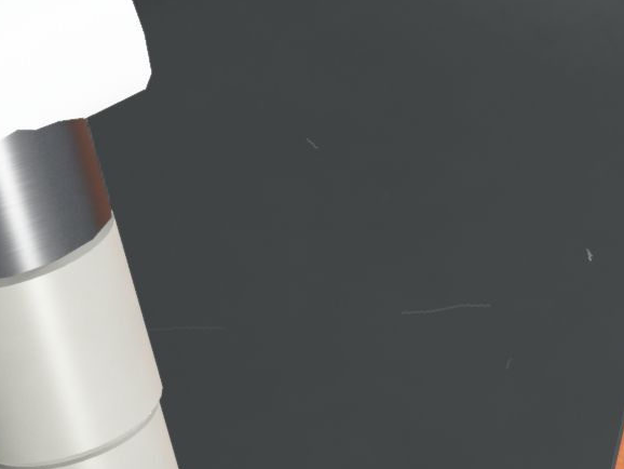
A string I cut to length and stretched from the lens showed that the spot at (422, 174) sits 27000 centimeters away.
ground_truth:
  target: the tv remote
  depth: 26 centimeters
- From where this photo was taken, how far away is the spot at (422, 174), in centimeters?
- That 27000 centimeters doesn't fit this picture. I'd estimate 145.9 centimeters.
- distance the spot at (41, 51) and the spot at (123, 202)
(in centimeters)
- Roughly 53.2 centimeters
